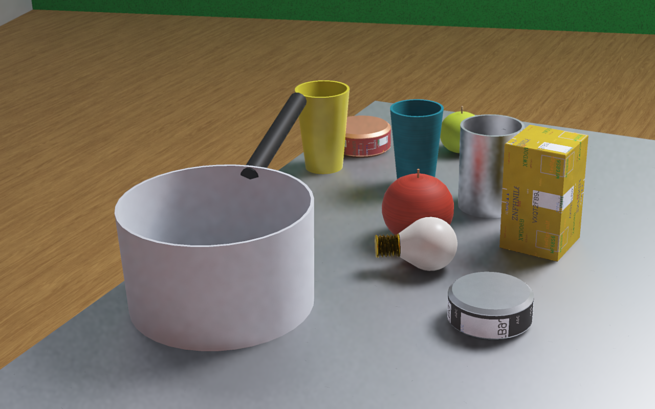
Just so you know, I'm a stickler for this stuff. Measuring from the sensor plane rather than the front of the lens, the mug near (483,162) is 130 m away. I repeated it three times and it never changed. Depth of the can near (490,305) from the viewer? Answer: 103cm
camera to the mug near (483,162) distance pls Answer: That 130 m doesn't fit this picture. I'd estimate 126.4cm.
